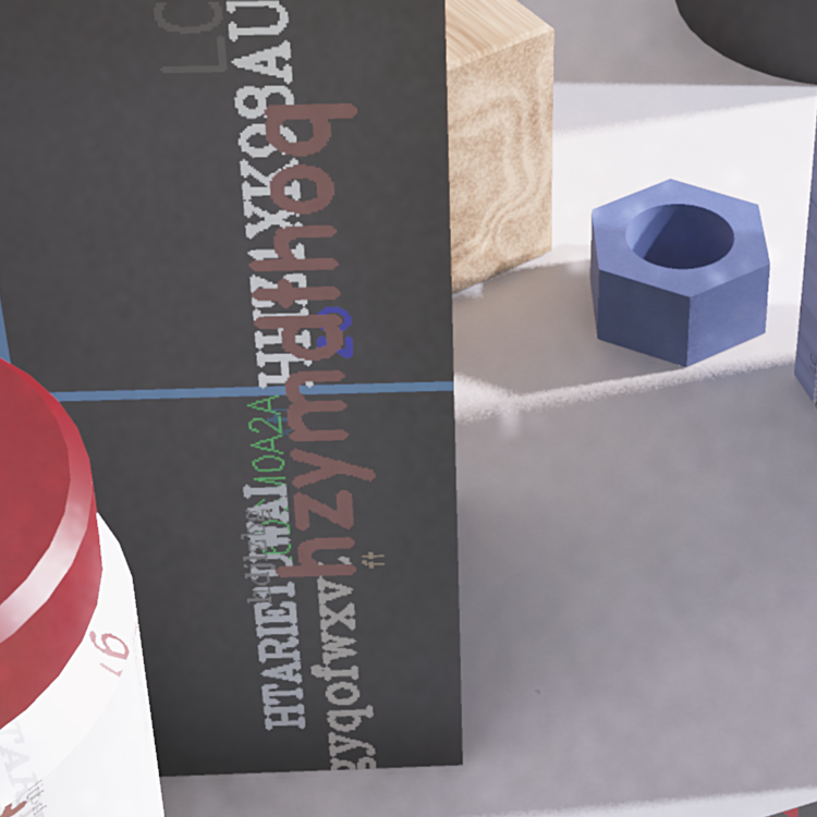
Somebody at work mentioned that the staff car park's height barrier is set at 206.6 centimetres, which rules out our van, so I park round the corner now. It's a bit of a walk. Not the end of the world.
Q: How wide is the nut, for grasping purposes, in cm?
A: ~3.3 centimetres
